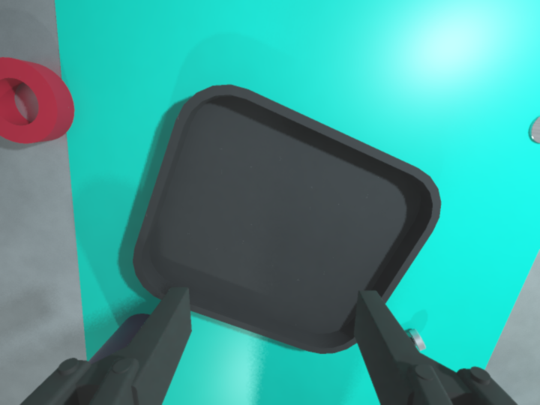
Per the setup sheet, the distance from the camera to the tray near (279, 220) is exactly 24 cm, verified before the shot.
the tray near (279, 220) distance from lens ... 24 cm.
